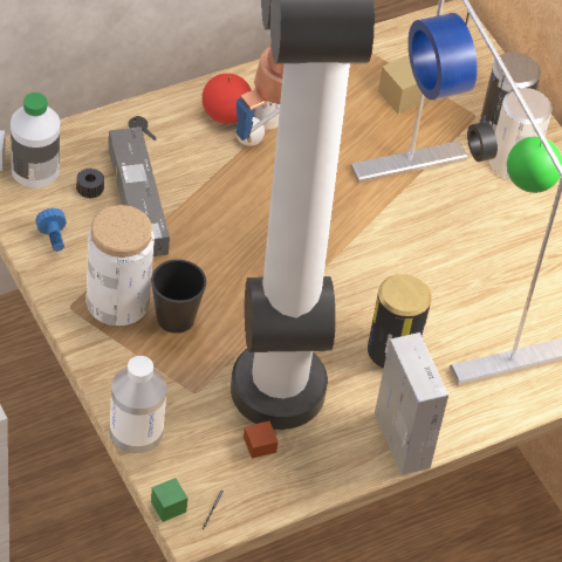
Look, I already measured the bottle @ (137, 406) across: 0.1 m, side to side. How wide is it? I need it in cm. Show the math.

Real size = 10.0 cm (as stated)
Answer: 10.0 cm
